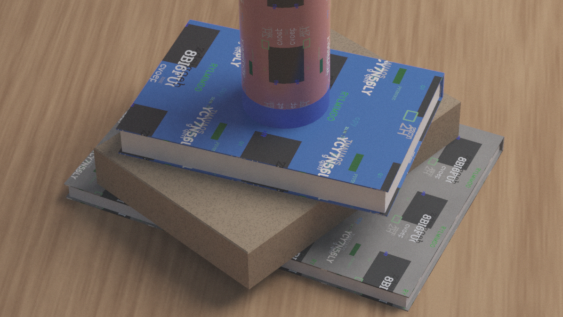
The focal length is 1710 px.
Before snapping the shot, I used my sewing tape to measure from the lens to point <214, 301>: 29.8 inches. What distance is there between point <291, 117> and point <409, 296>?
3.8 inches
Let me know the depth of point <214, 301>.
29.8 inches
